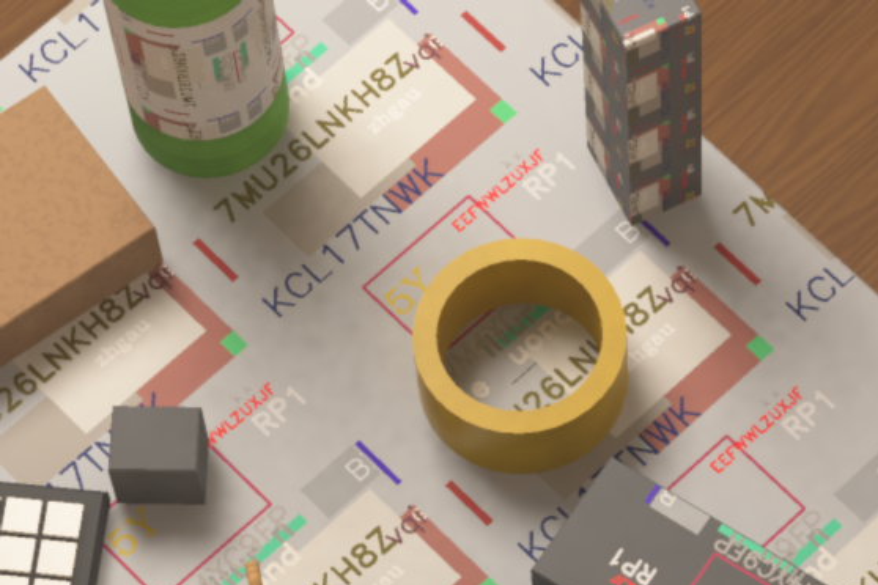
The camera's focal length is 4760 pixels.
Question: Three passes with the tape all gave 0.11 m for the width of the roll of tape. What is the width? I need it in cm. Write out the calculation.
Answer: True size ≈ 11.0 cm (as stated)
So the width is 11.0 cm.
